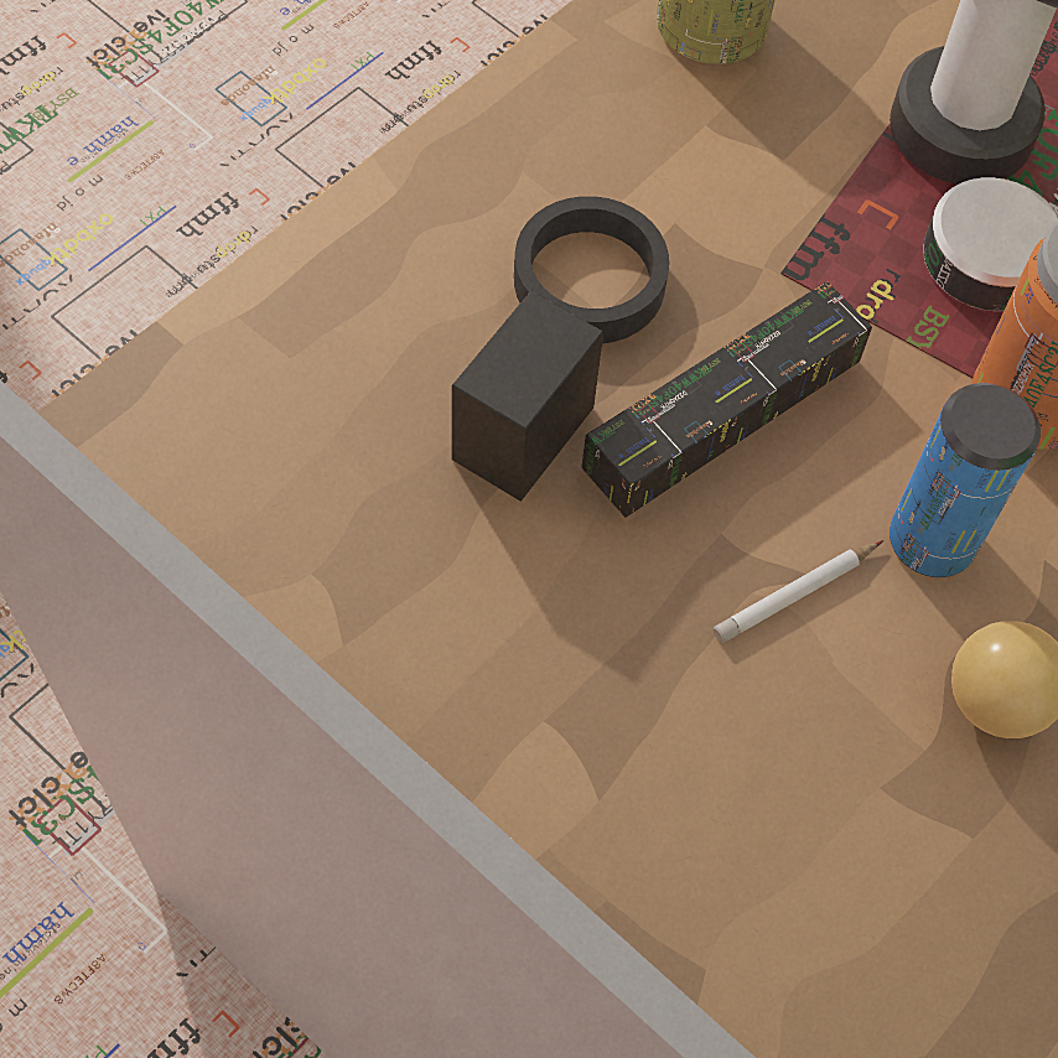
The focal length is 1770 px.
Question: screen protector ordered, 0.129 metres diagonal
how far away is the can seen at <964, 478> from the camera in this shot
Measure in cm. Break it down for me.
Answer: Actual size ≈ 5.0 cm
Opposite edges: (920, 459), (1005, 501)
Apparent size = √((1005 - 920)² + (501 - 459)²) = 95 px
Depth = focal length · actual size / apparent size = 1770 · 5.0 / 95 = 93.2 cm
